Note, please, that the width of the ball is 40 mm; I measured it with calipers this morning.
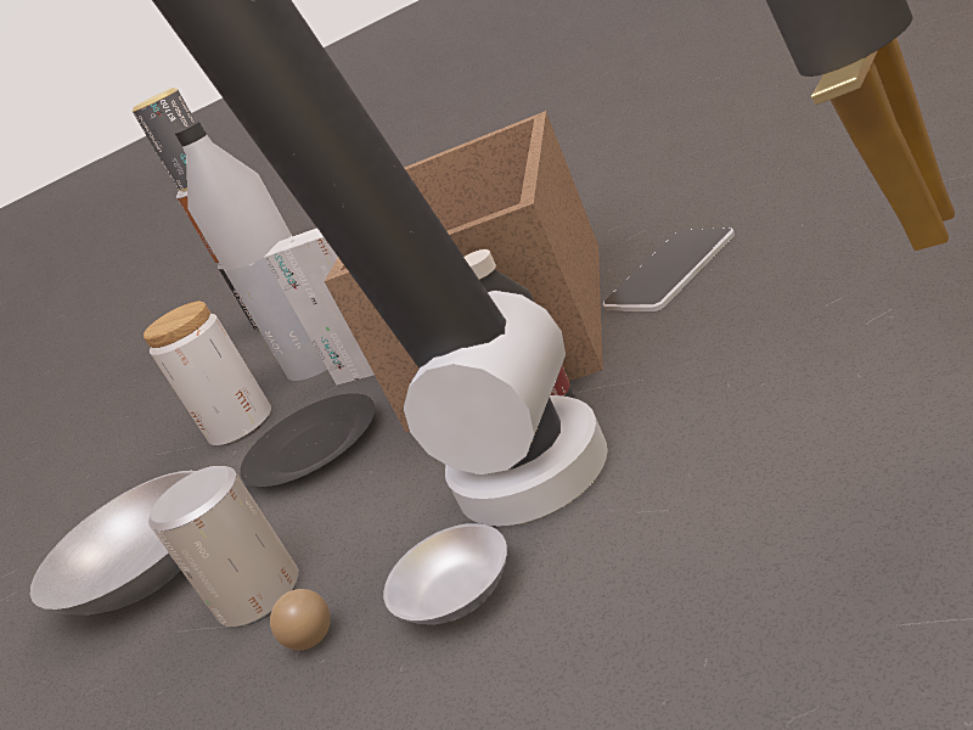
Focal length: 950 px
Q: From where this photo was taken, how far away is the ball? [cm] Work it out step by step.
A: Real size = 4.0 cm (as stated)
Edge pixels: (279, 640), (321, 598)
Apparent size = sqrt((321 - 279)**2 + (640 - 598)**2) = 59 px
Distance from the camera = focal length * real size / apparent size = 950 * 4.0 / 59 = 64.4 cm
